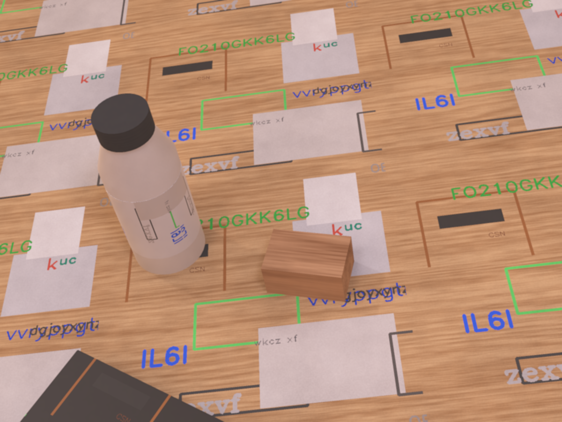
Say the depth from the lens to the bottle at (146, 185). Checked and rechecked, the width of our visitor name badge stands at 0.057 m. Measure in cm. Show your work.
Physical size ≈ 4.2 cm
Opposite edges: (108, 196), (183, 171)
Apparent size = √((183 - 108)² + (196 - 171)²) = 79 px
Focal length ≈ 850 px
Depth = focal length × physical size / apparent size = 850 × 4.2 / 79 = 45.2 cm
